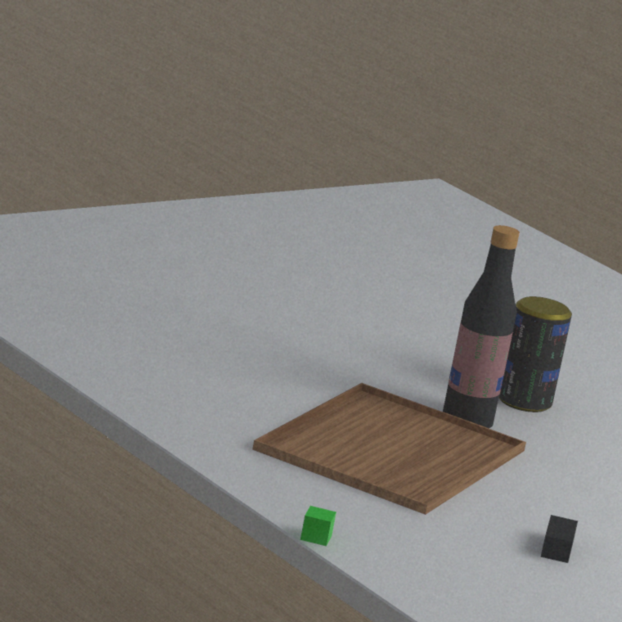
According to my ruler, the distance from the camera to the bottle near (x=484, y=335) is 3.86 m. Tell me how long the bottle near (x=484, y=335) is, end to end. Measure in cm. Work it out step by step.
Distance = 386.0 cm, as given
Edge pixels: (467, 420), (507, 226)
Apparent size = √((507 − 467)² + (420 − 226)²) = 198 px
Focal length ≈ 2950 px
Actual size = distance × apparent size / focal length = 386.0 × 198 / 2950 = 25.9 cm
